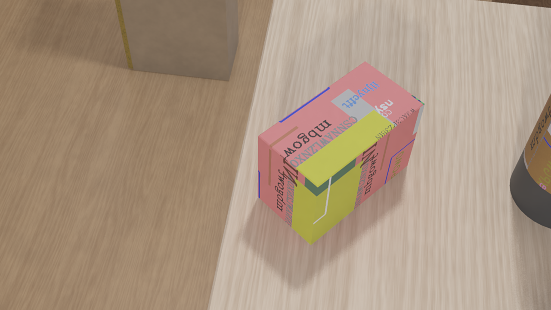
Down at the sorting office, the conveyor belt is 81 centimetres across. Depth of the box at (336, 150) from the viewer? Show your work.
Actual span ≈ 14.4 cm
Opposite edges: (266, 205), (405, 90)
Span in pixels = √((405 - 266)² + (205 - 90)²) = 180 px
Focal length ≈ 700 px
Depth = focal length × actual span / span in pixels = 700 × 14.4 / 180 = 56.0 cm
